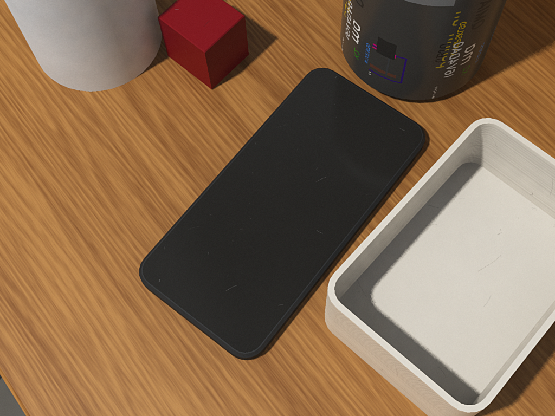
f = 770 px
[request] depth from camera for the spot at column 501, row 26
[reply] 0.418 meters.
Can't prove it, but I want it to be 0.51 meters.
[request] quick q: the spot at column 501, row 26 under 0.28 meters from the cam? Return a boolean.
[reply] False
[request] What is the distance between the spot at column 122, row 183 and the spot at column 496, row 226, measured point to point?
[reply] 0.185 meters.
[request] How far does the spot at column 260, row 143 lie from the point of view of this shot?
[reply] 0.384 meters.
